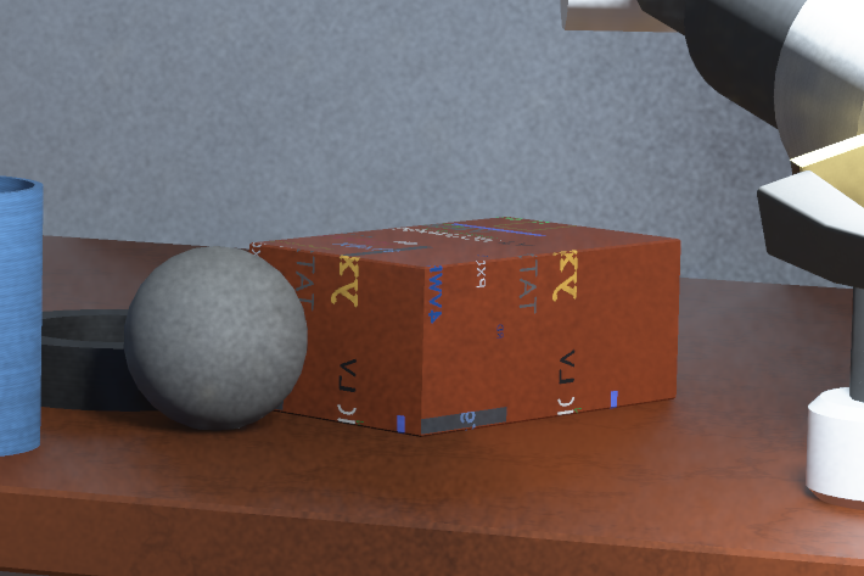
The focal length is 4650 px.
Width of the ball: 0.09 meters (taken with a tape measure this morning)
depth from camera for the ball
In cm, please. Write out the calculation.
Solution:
True size = 9.0 cm, as given
Endpoints: (124, 337), (307, 337)
Apparent size = 307 - 124 = 183 px
Depth = focal length · true size / apparent size = 4650 · 9.0 / 183 = 228.7 cm
